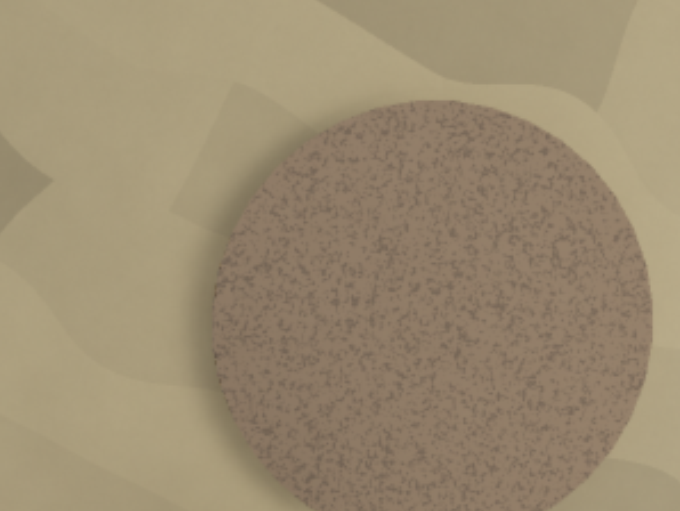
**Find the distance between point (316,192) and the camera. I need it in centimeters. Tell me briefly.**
Measured from the camera, point (316,192) is 14 cm away.

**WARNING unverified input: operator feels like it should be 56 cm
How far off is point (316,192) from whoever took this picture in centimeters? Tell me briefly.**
The depth of point (316,192) is 14 cm.

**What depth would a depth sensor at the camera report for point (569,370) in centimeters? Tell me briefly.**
The distance between the lens and point (569,370) is 14.9 cm.

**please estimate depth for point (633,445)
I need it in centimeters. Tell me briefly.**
Point (633,445) is at a depth of 15.5 cm.

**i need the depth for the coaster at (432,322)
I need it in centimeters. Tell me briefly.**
The range from the camera to the coaster at (432,322) is 14.3 cm.

